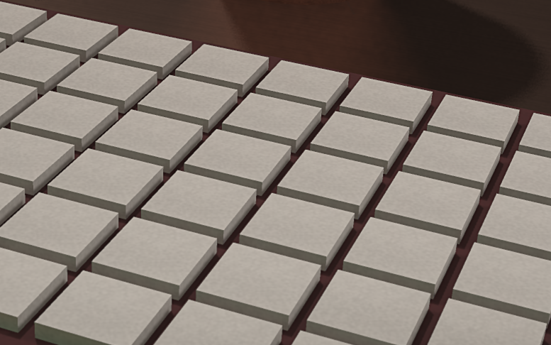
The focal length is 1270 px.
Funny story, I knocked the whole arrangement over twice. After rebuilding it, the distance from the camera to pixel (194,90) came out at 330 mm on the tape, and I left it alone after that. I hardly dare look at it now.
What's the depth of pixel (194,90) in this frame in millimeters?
330 mm
